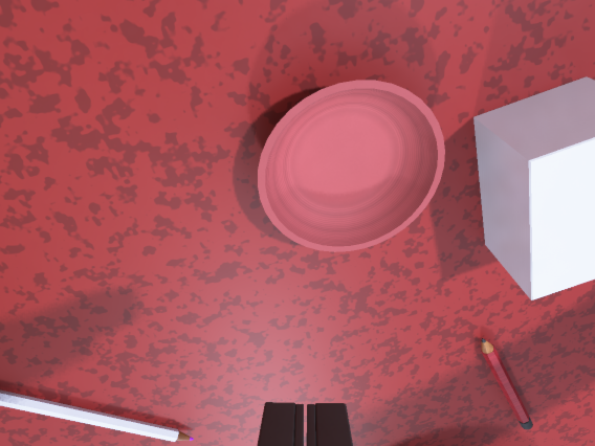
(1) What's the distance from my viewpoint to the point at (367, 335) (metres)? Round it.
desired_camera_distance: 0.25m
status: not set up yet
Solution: 0.27m.
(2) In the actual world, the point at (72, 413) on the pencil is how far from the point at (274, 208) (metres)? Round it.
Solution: 0.17m.
